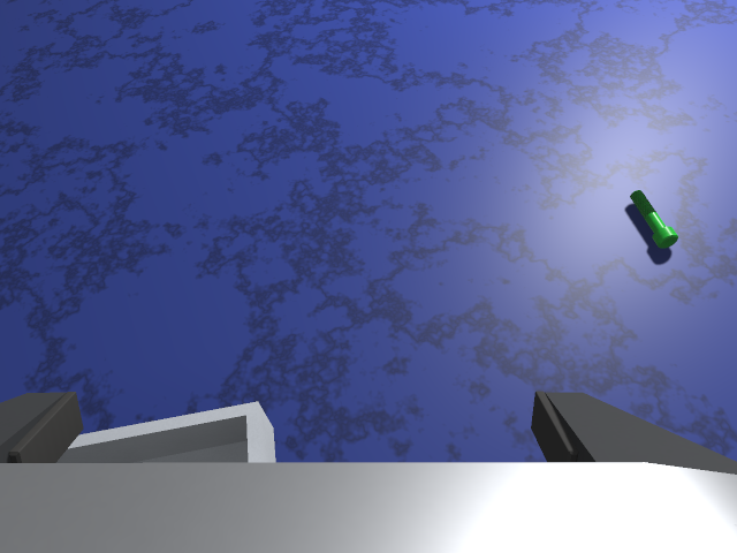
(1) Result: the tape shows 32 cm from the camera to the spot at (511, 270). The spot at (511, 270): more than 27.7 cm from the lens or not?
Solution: yep
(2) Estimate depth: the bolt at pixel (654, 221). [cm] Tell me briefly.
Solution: 32.3 cm from the camera.
